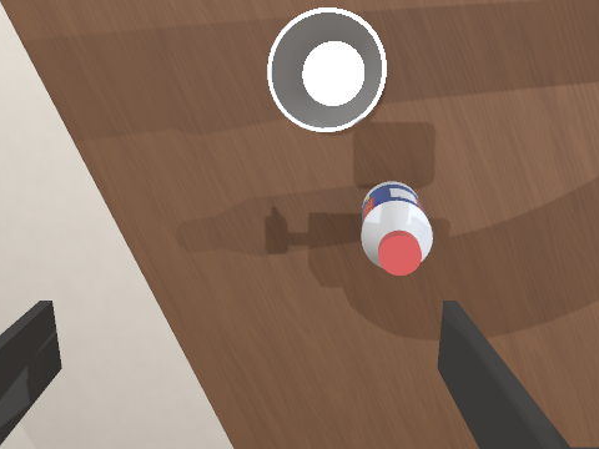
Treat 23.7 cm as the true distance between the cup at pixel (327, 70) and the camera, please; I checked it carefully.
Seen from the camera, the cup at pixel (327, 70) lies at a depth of 23.7 cm.
